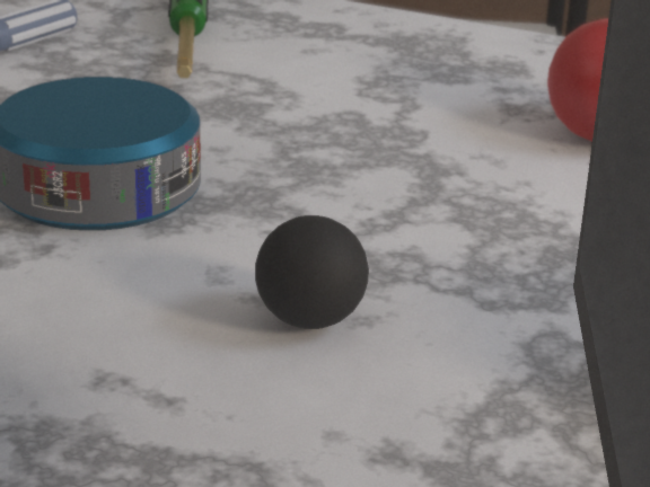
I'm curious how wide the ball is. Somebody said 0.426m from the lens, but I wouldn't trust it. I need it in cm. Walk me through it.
Distance from the camera ≈ 49.3 cm
Edge pixels: (255, 272), (368, 272)
Size in the image = 368 - 255 = 113 px
Focal length ≈ 1440 px
Real size = distance from the camera · size in the image / focal length = 49.3 · 113 / 1440 = 3.9 cm
